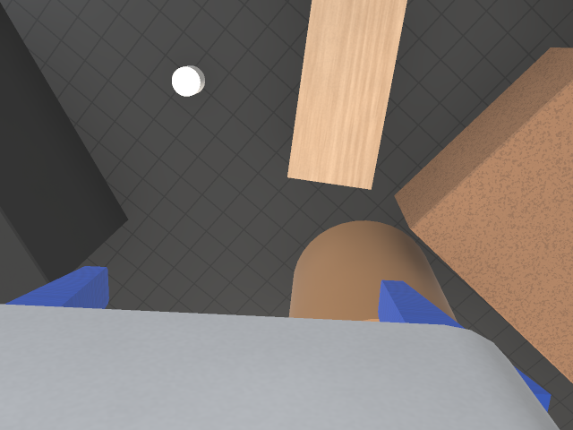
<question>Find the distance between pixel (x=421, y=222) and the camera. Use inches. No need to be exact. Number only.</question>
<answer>10</answer>
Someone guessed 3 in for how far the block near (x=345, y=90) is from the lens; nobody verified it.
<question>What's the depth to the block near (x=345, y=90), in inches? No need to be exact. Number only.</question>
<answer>9</answer>
